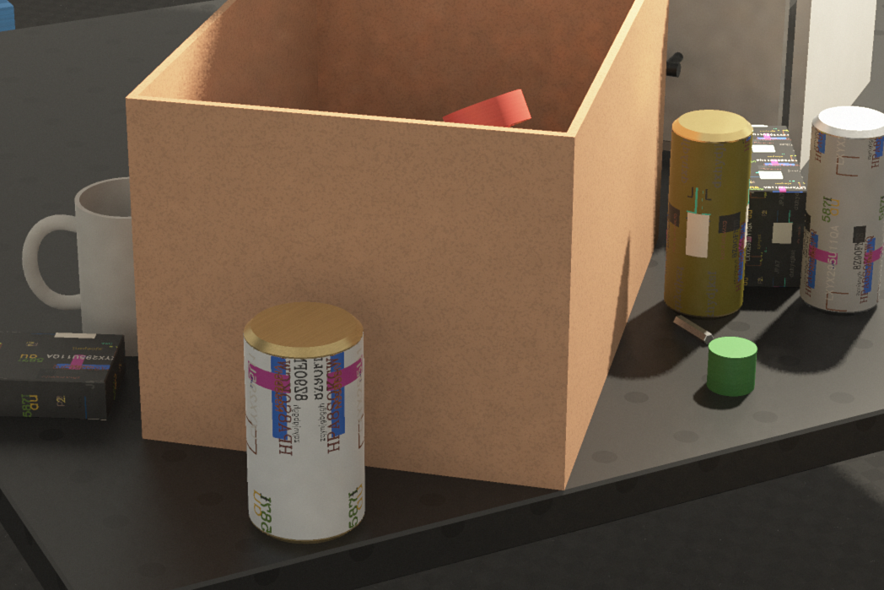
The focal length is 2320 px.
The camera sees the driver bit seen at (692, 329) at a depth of 5 feet.
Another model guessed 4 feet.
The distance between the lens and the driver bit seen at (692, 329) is 5 feet.
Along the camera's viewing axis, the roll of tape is 5 feet out.
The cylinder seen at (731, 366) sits 5 feet from the camera.
